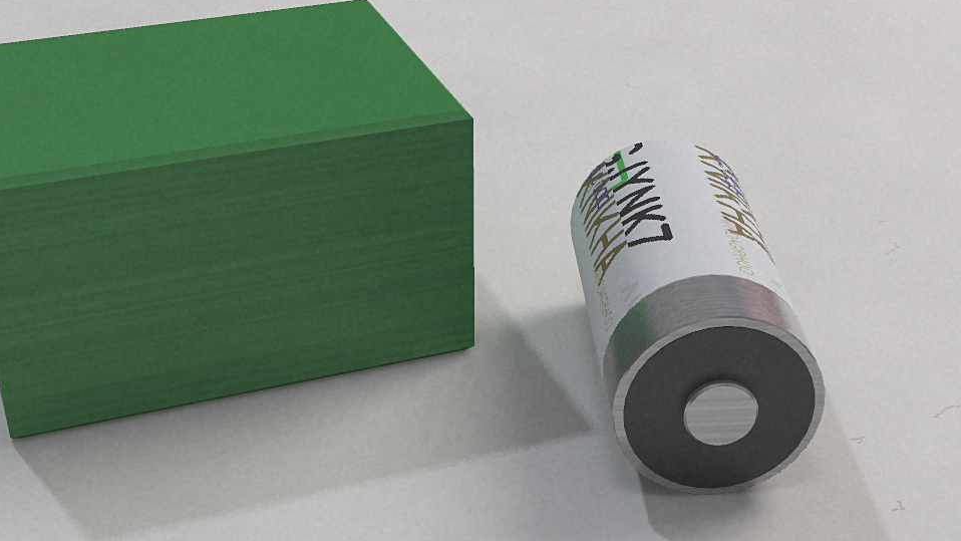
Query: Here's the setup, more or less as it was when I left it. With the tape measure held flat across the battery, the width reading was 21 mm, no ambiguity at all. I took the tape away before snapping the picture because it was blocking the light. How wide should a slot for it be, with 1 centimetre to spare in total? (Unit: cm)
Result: 3.1
